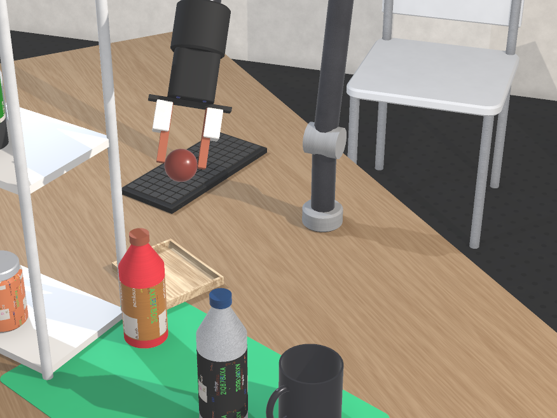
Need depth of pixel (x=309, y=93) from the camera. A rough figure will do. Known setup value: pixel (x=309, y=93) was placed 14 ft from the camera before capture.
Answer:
14 ft
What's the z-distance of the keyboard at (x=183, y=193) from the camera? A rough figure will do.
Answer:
7 ft
